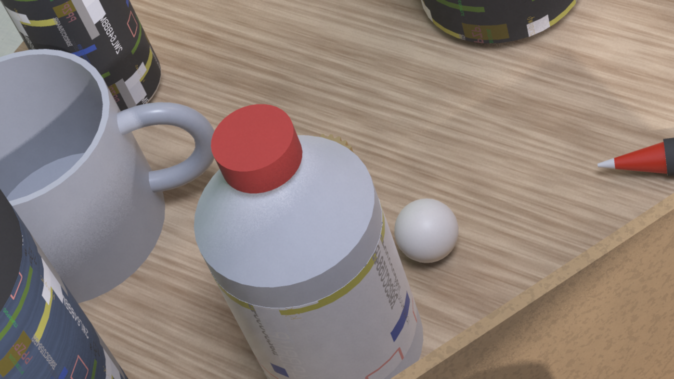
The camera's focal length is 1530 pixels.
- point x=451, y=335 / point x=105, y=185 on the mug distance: 0.16 metres.
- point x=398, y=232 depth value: 0.649 metres.
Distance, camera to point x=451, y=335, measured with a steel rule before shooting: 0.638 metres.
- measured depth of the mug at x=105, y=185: 0.656 metres.
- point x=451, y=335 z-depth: 0.638 metres.
